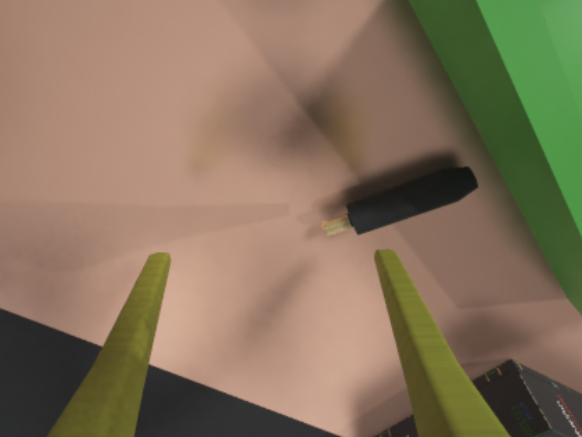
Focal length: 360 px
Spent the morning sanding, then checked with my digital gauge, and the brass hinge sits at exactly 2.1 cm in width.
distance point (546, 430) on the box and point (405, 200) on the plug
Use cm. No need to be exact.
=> 13
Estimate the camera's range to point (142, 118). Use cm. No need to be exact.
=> 11
